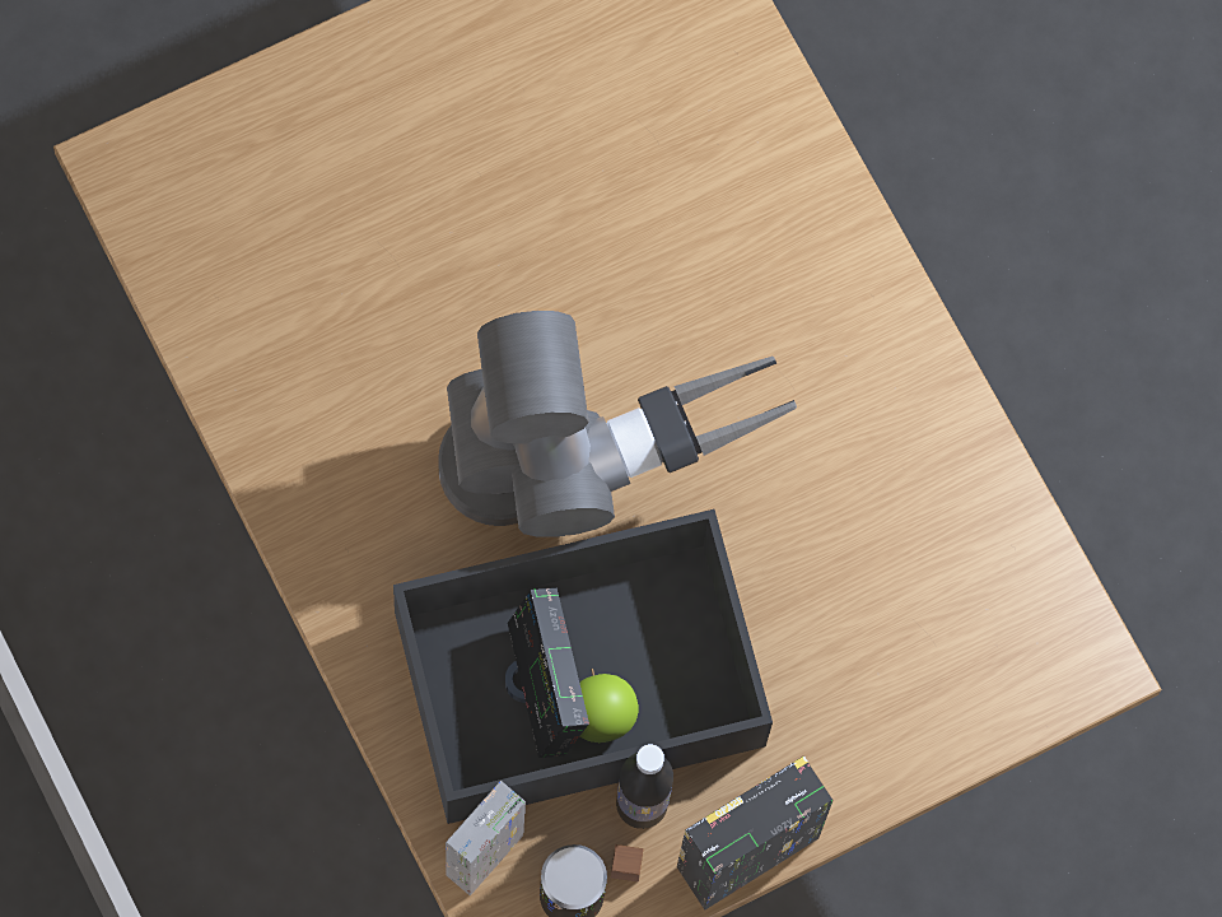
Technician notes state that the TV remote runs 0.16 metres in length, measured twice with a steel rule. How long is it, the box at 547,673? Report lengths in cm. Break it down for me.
Distance from the camera ≈ 499.5 cm
Endpoints: (529, 593), (566, 752)
Apparent size = √((566 − 529)² + (752 − 593)²) = 163 px
Focal length ≈ 4370 px
True size = distance from the camera × apparent size ÷ focal length = 499.5 × 163 ÷ 4370 = 18.6 cm
